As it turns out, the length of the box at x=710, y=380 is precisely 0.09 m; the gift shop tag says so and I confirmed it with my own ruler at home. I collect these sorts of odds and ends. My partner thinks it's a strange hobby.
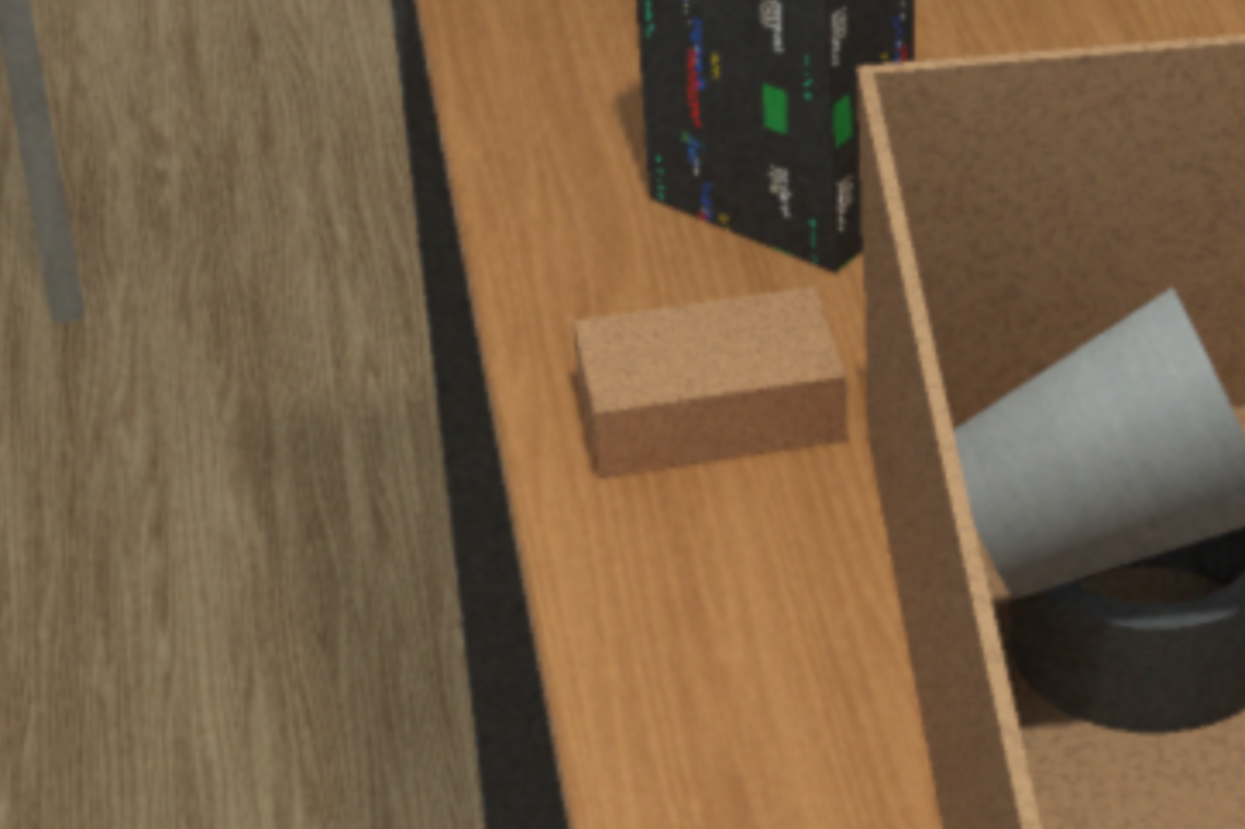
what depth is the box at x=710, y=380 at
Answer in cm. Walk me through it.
True size ≈ 9.0 cm, as given
Edges: (584, 399), (839, 361)
Size in pixels = √((839 − 584)² + (399 − 361)²) = 258 px
Focal length ≈ 3540 px
Distance from the camera = focal length × true size ÷ size in pixels = 3540 × 9.0 ÷ 258 = 123.5 cm
